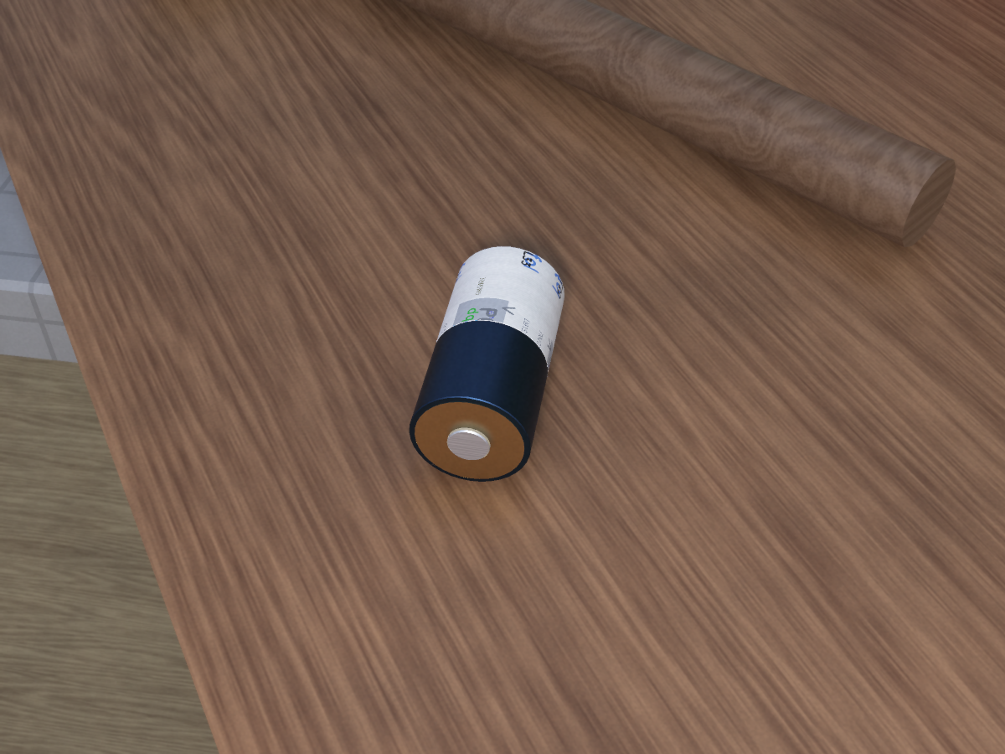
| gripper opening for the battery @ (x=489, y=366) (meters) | 0.025 |
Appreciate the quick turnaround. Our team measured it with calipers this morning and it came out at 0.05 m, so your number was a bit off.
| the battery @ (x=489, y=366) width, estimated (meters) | 0.05 |
